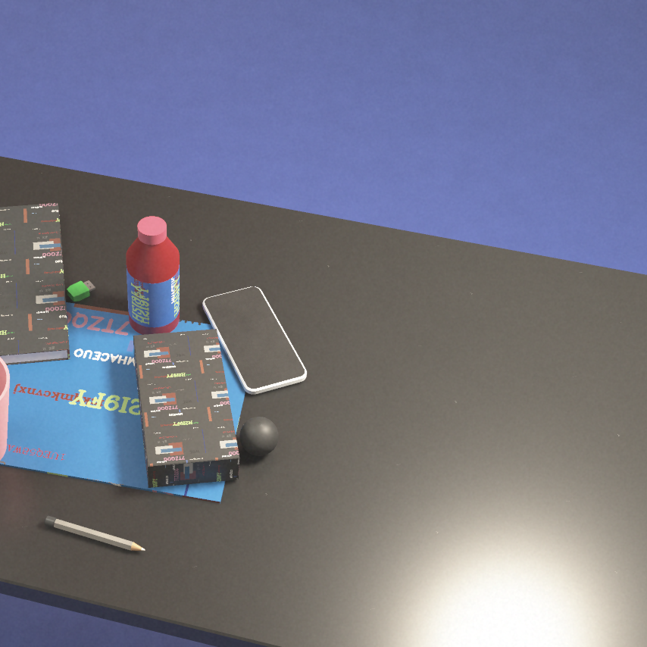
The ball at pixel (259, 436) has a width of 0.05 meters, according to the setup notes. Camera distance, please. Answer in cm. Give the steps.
Actual span ≈ 5.0 cm (your figure)
Endpoints: (245, 422), (272, 449)
Span in the image = √((272 − 245)² + (449 − 422)²) = 38 px
Focal length ≈ 1150 px
Depth = focal length × actual span / span in the image = 1150 × 5.0 / 38 = 151.3 cm
